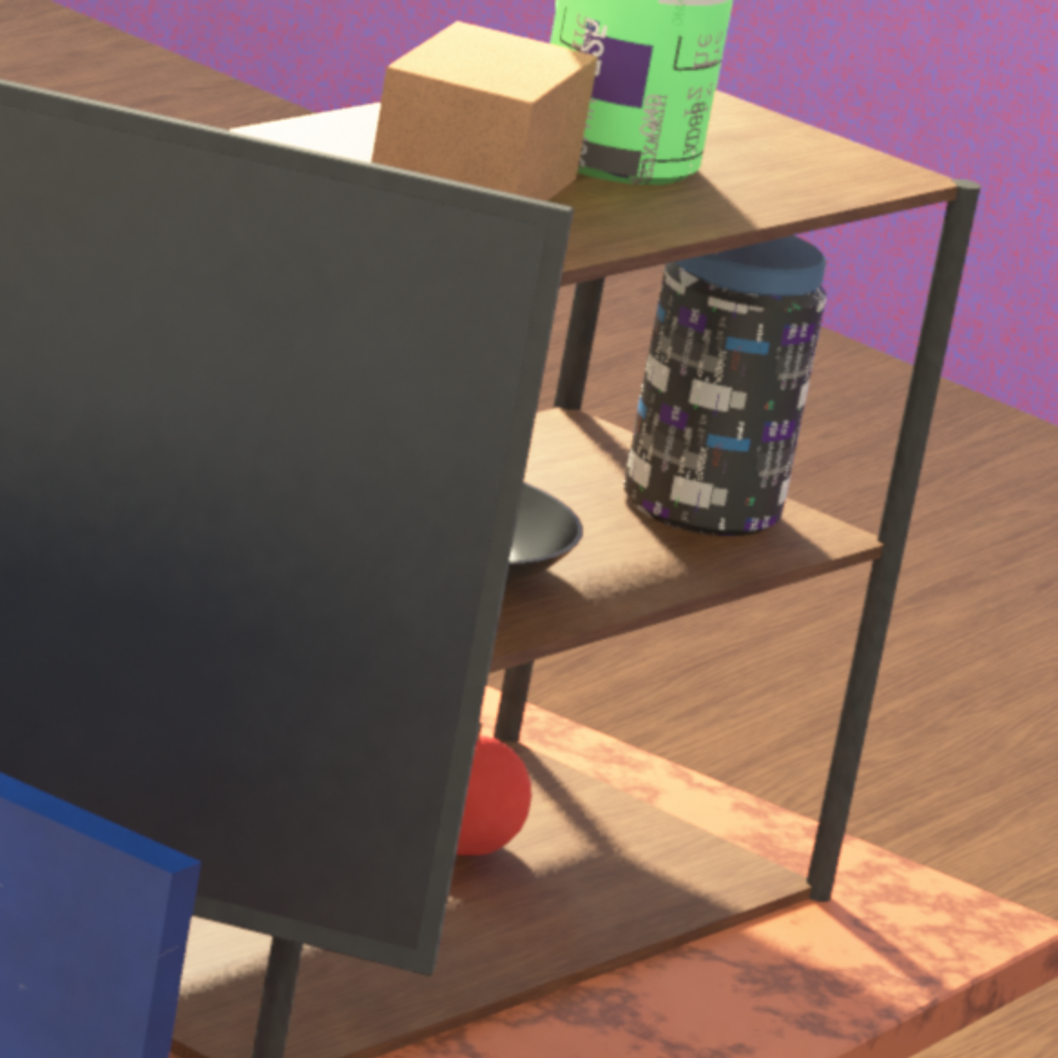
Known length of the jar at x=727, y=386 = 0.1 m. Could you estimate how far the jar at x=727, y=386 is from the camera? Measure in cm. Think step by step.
Real span = 10.0 cm (given)
Edges: (698, 531), (752, 244)
Span in pixels = √((752 - 698)² + (531 - 244)²) = 292 px
Focal length ≈ 5720 px
Distance from the camera = focal length · real span / span in pixels = 5720 · 10.0 / 292 = 195.9 cm
